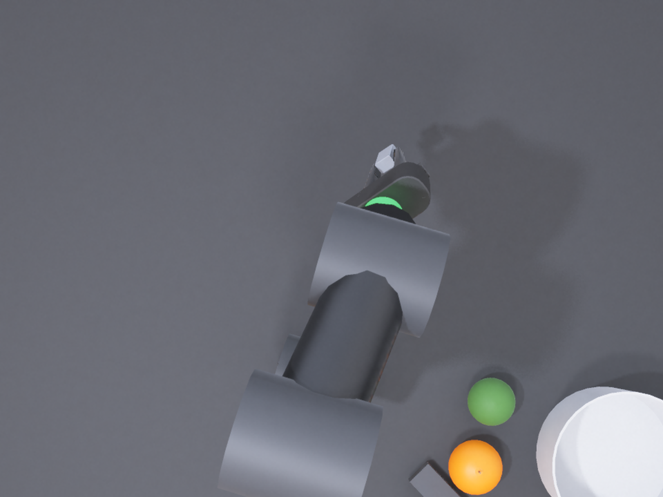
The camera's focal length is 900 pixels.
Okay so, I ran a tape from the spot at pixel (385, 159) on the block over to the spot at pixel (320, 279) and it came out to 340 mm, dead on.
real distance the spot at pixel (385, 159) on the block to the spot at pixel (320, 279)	340 mm
